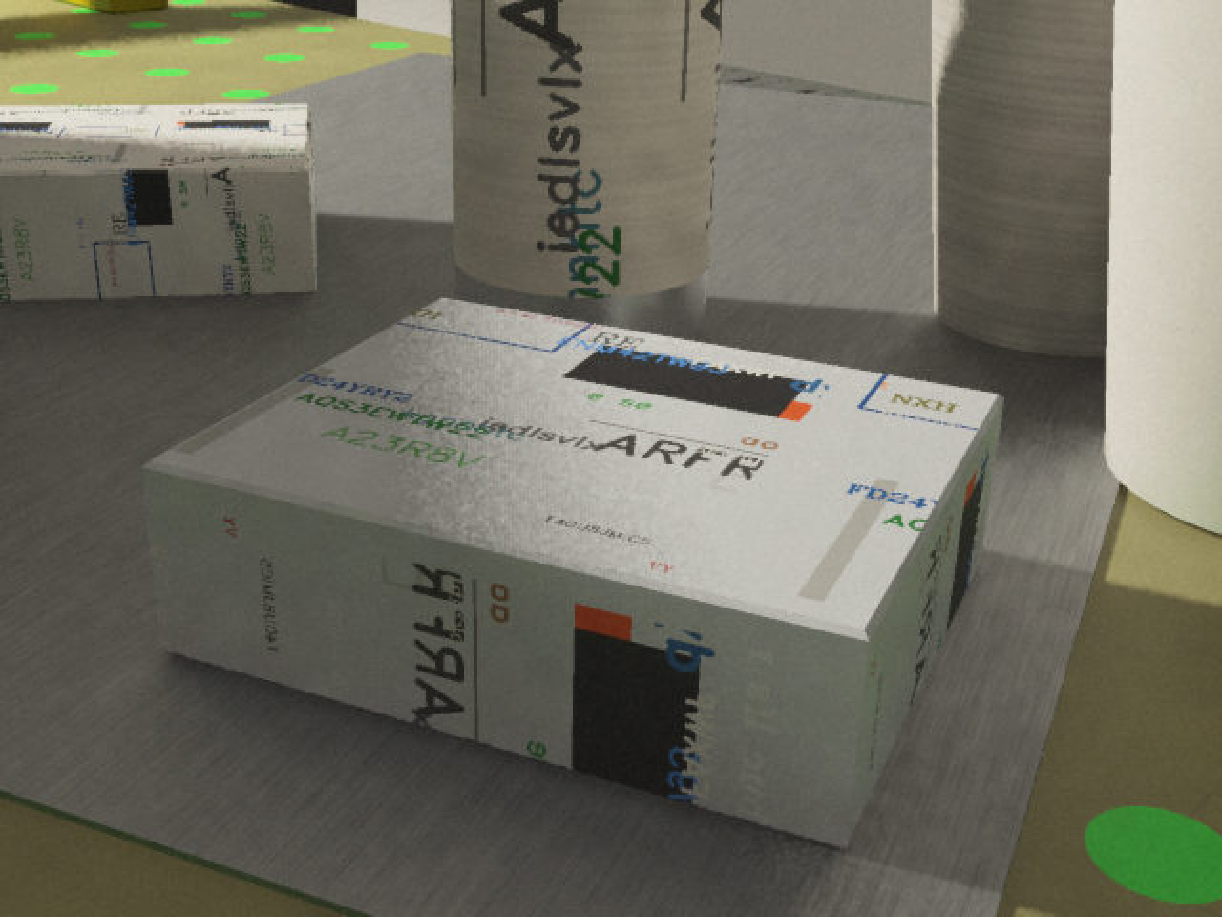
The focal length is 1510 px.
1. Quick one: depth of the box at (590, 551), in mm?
Approximately 169 mm.
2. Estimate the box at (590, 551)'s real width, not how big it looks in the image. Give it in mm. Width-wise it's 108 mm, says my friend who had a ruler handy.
108 mm.
